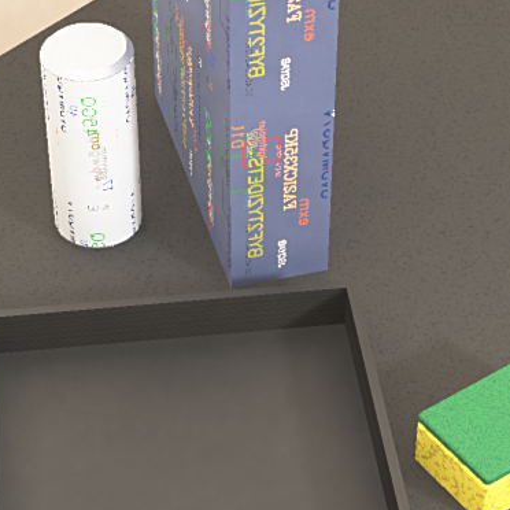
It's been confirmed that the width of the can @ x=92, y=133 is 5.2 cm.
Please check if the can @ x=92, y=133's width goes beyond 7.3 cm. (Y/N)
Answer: N
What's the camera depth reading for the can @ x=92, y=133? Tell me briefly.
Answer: Depth: 109.1 cm.
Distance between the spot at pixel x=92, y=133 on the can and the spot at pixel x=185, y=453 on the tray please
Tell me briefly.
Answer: 19.6 cm
